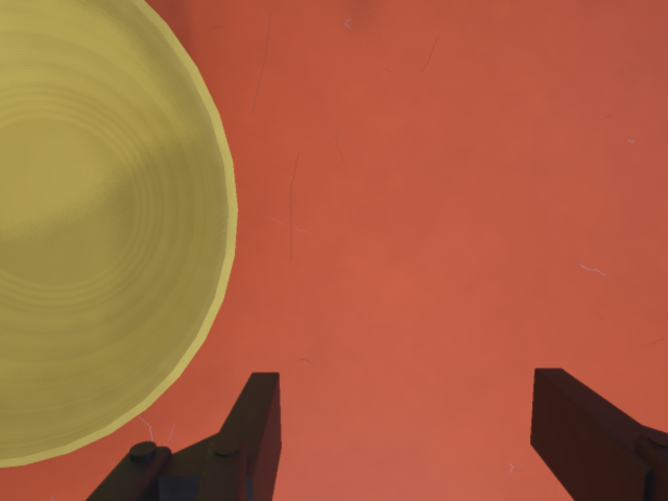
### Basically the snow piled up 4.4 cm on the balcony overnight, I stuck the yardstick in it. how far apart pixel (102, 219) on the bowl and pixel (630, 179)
The distance is about 25.4 cm.

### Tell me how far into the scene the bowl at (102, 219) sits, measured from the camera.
20.2 cm.

